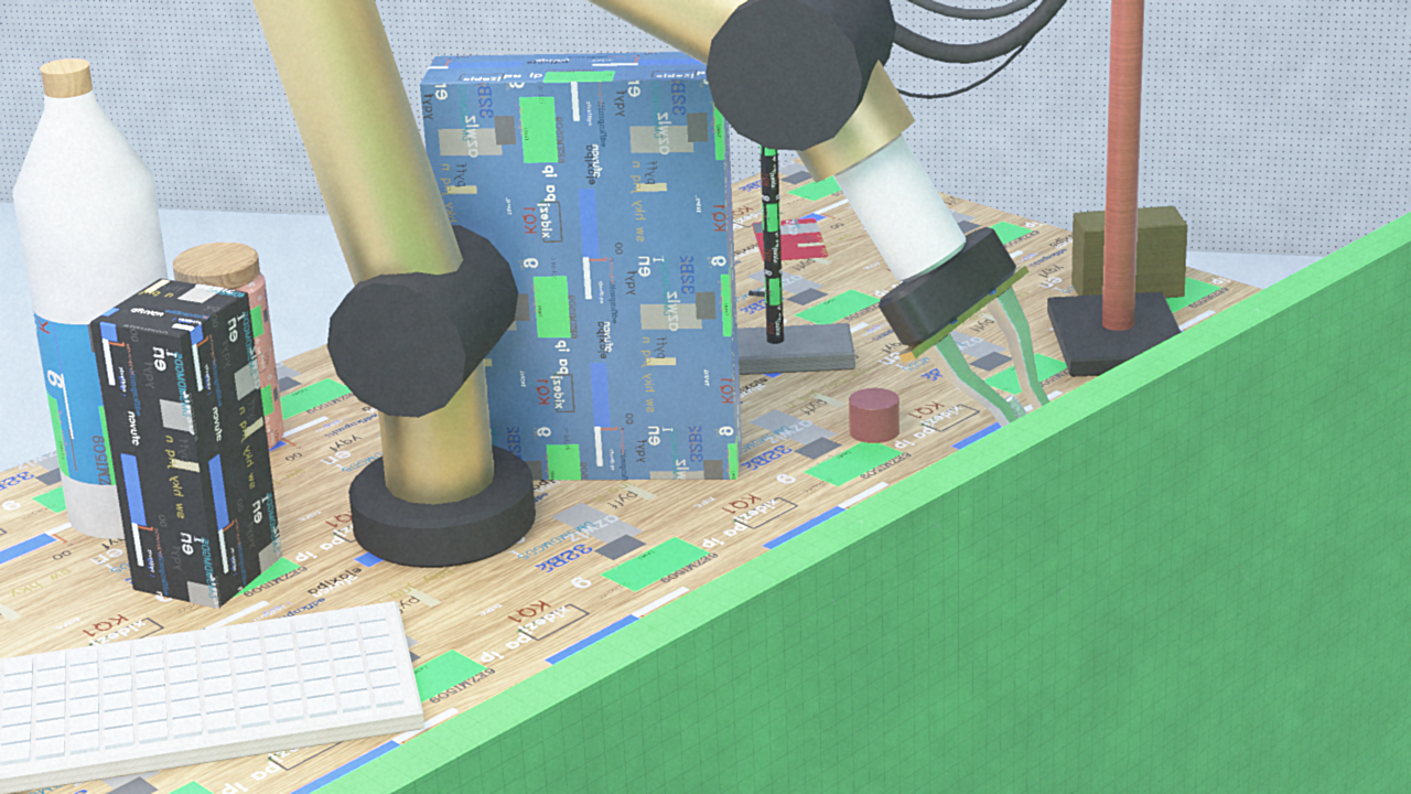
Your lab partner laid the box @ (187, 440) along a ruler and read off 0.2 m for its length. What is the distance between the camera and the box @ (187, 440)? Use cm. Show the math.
Actual span ≈ 20.0 cm (your figure)
Edge pixels: (165, 280), (208, 605)
Span in the image = √((208 - 165)² + (605 - 280)²) = 328 px
Focal length ≈ 2540 px
Depth = focal length × actual span / span in the image = 2540 × 20.0 / 328 = 154.9 cm
